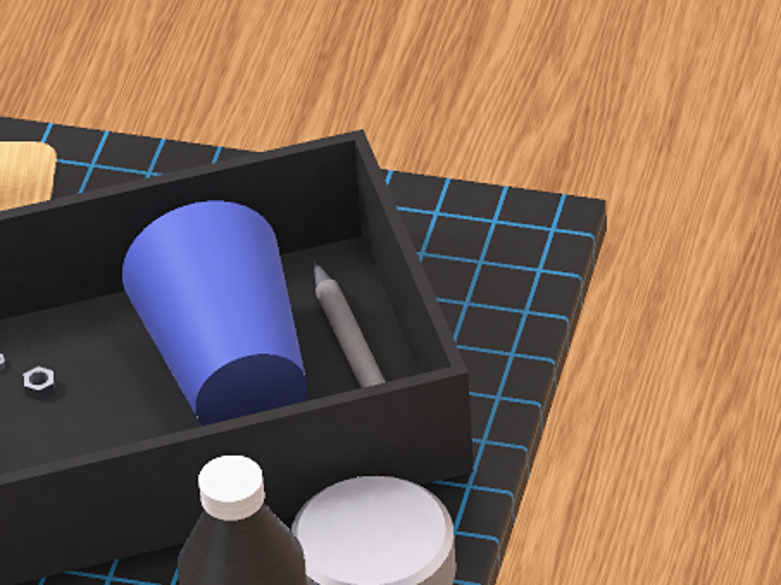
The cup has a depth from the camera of 2.14 m.
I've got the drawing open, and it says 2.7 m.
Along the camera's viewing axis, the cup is 2.7 m out.
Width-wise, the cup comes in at 0.1 m.
